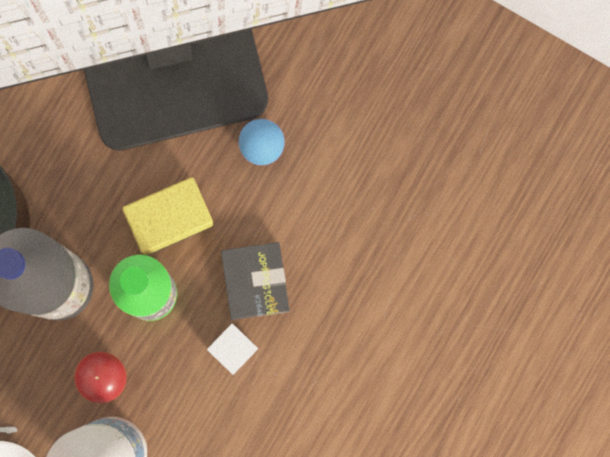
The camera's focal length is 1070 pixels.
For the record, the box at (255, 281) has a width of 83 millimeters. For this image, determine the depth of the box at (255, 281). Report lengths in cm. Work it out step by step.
Actual span = 8.3 cm, as given
Endpoints: (225, 285), (284, 276)
Span in pixels = √((284 - 225)² + (285 - 276)²) = 60 px
Distance = focal length × actual span / span in pixels = 1070 × 8.3 / 60 = 148.0 cm
